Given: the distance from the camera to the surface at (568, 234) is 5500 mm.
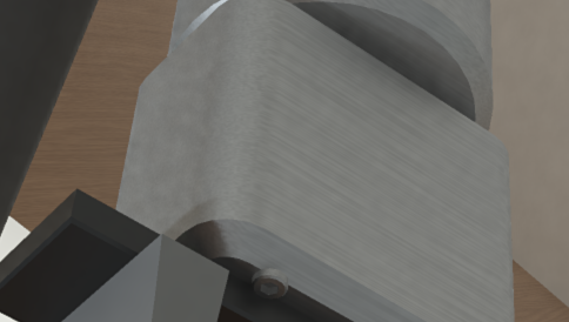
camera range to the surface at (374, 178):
333 mm
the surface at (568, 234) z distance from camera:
5500 mm
